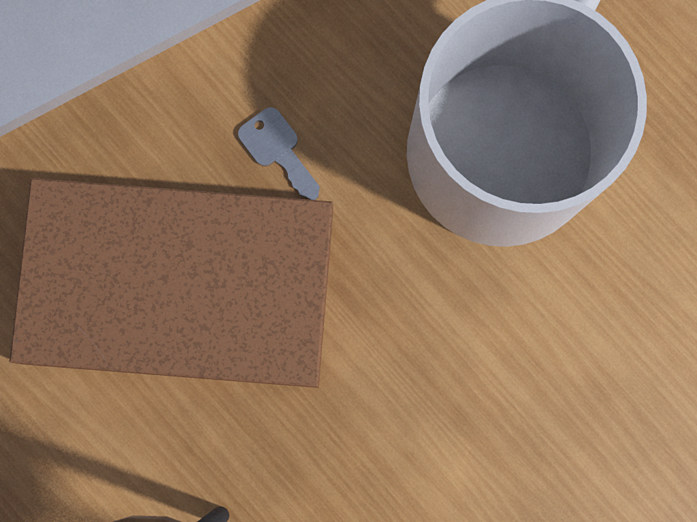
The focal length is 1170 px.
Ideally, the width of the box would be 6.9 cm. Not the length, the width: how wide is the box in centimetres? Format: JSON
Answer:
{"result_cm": 7.1}
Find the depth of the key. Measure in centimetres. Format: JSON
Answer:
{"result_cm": 47.1}
